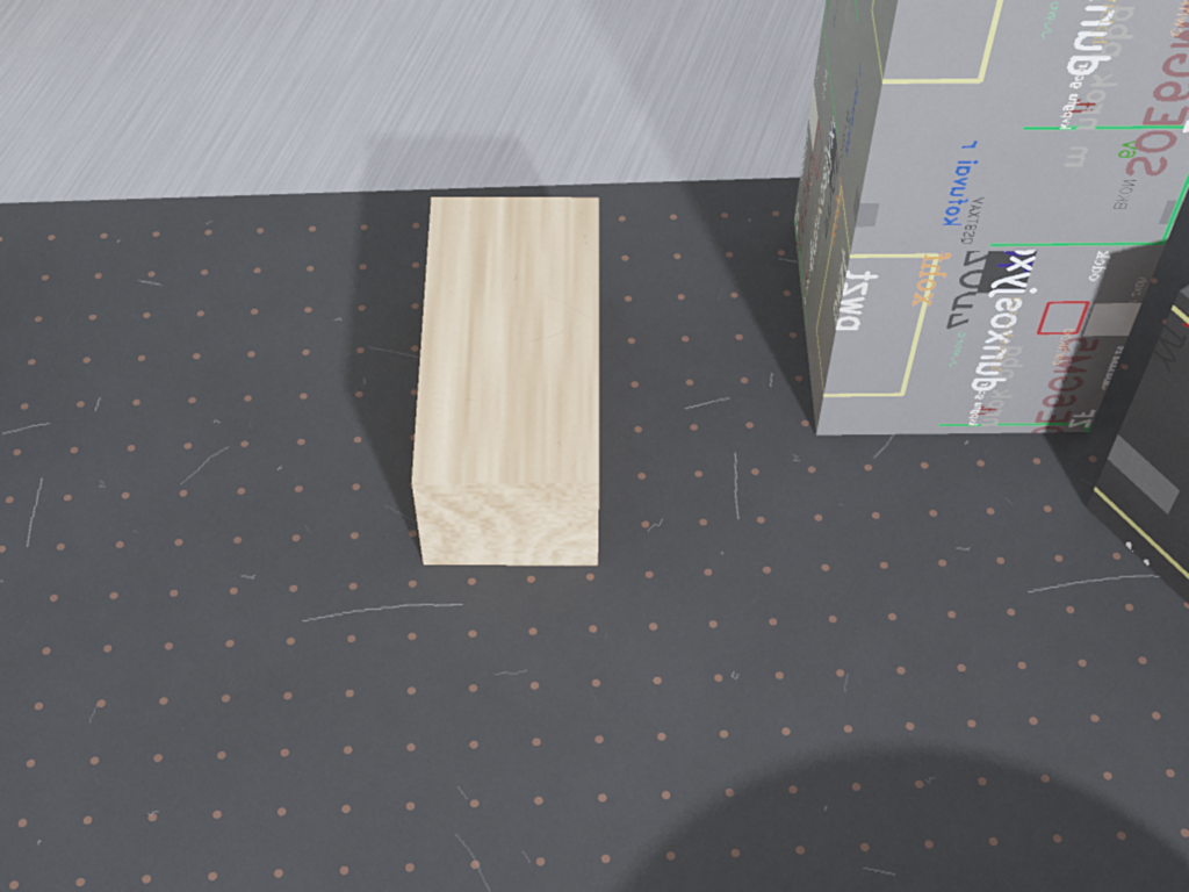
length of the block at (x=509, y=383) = 9 centimeters.
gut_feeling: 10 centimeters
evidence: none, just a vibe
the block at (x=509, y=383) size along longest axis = 9 centimeters.
